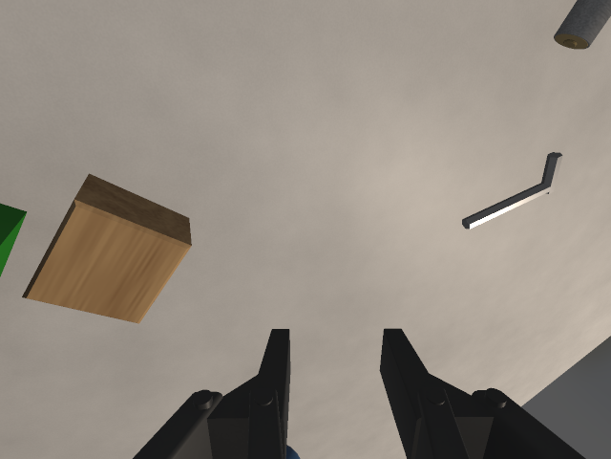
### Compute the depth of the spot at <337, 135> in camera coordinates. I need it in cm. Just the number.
16.5

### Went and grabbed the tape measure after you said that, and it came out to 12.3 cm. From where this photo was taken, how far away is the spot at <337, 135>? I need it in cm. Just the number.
12.3

